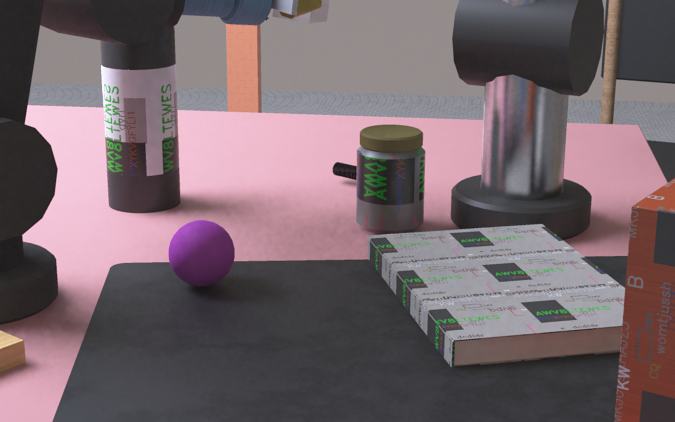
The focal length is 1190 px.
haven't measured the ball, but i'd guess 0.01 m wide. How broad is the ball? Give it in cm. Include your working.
Depth ≈ 101.0 cm
Opposite edges: (168, 253), (234, 253)
Size in the image = 234 − 168 = 66 px
Physical size = depth × size in the image ÷ focal length = 101.0 × 66 ÷ 1190 = 5.6 cm
